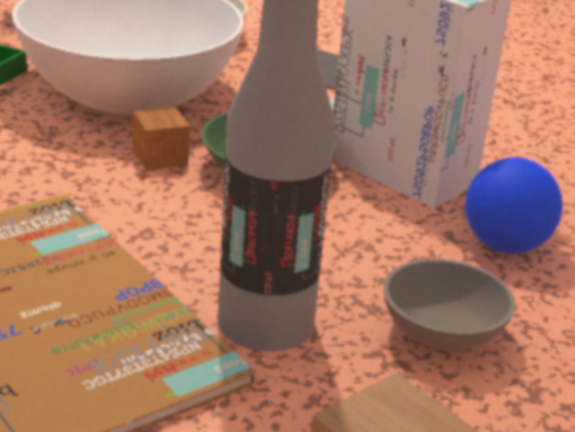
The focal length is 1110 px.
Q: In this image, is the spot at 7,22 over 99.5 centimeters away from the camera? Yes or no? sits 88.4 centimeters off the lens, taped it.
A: No
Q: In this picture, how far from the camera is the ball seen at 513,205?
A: That's 60.1 centimeters.
